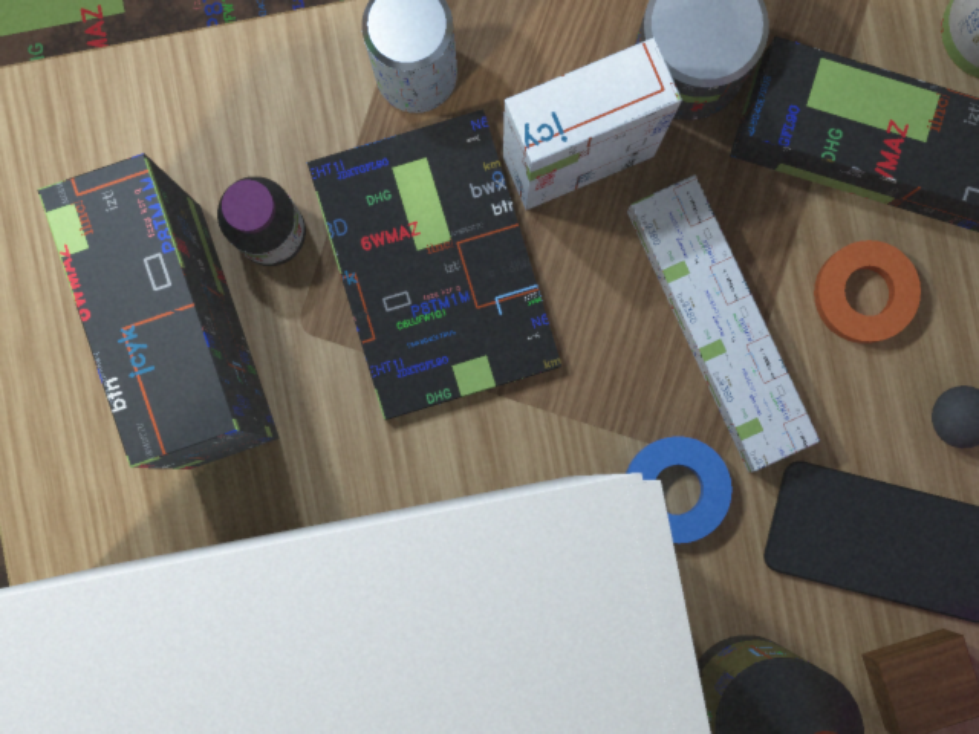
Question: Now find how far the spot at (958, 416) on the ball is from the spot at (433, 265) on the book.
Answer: About 341 mm.

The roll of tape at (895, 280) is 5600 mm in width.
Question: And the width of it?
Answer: Roughly 67 mm. The 5600 mm figure must have the wrong number or unit.

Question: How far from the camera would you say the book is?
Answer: About 1192 mm.

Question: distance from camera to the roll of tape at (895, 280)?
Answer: About 1190 mm.

